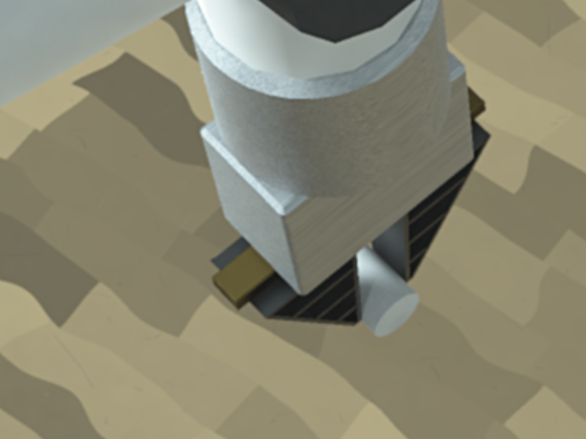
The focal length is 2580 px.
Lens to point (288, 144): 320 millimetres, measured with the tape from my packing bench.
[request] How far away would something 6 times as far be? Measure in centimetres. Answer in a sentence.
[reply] That comes to 192 cm.
